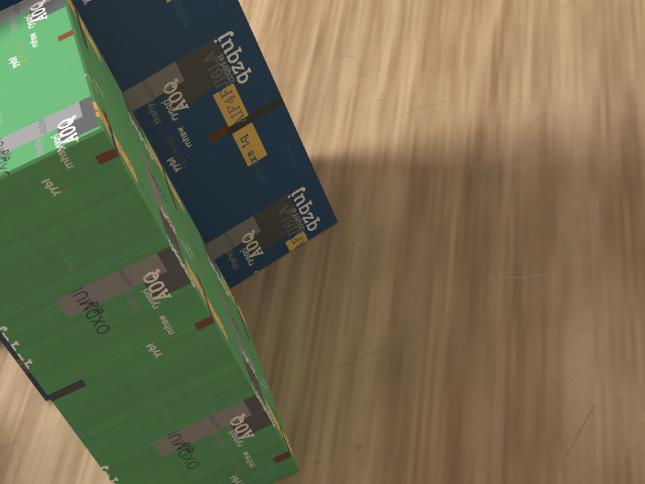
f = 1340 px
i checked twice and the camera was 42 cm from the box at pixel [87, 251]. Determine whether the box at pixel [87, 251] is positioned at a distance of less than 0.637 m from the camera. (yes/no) yes
